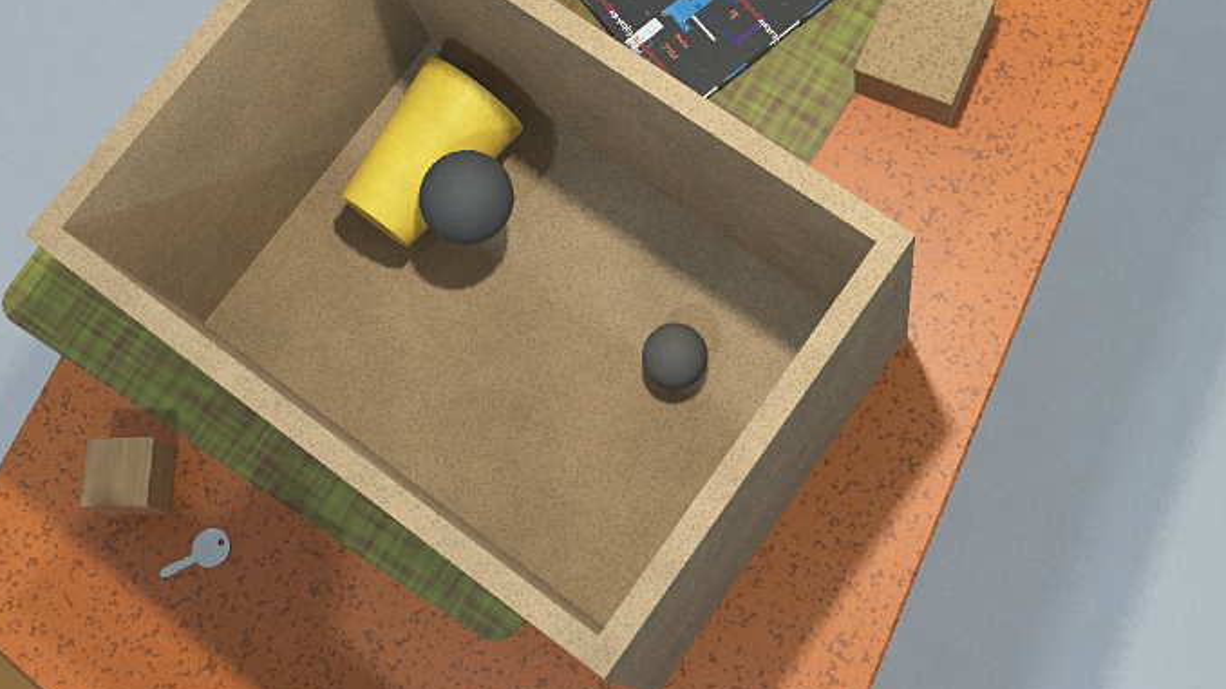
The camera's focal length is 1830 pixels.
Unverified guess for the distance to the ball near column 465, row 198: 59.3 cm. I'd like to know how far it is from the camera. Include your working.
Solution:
Actual span ≈ 5.4 cm
Endpoints: (420, 197), (512, 197)
Span in the image = 512 - 420 = 92 px
Distance from the camera = focal length × actual span / span in the image = 1830 × 5.4 / 92 = 107.4 cm
